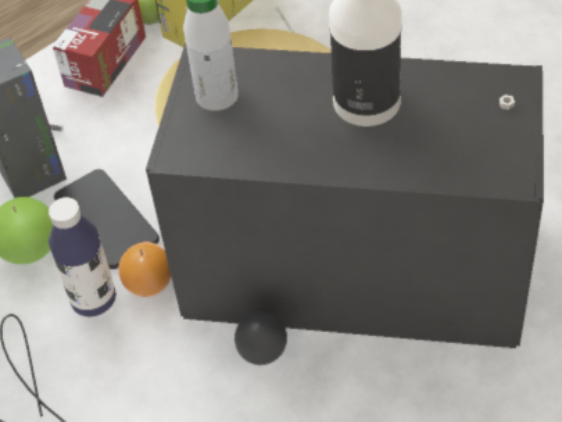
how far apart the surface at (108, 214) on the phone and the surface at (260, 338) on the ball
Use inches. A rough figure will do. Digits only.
11
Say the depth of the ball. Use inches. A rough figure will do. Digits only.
45
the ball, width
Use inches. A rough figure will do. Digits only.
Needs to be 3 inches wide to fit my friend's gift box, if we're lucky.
2
